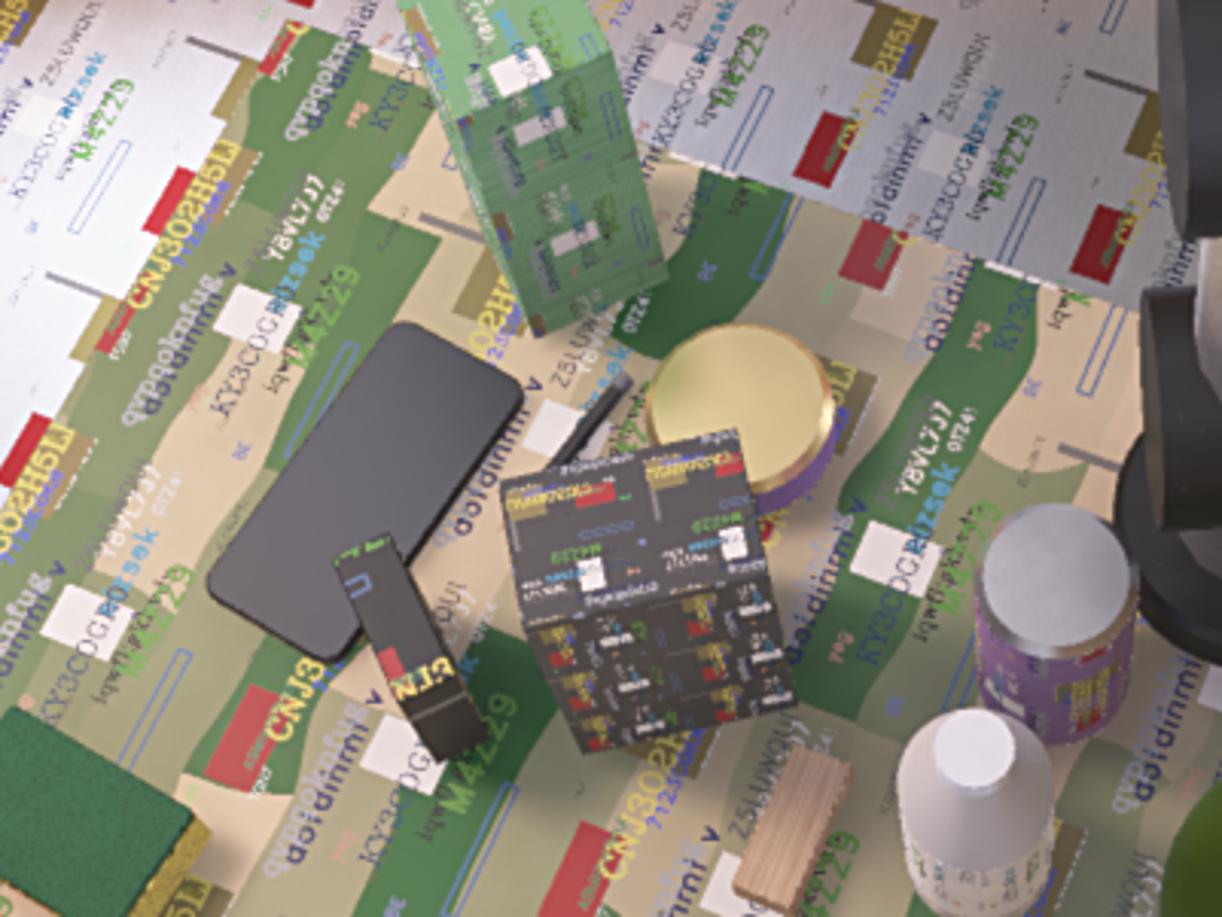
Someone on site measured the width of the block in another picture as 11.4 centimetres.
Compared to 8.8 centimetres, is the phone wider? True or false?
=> False
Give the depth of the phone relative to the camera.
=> 126.6 centimetres
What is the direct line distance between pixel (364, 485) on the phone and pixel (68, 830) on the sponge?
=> 20 centimetres
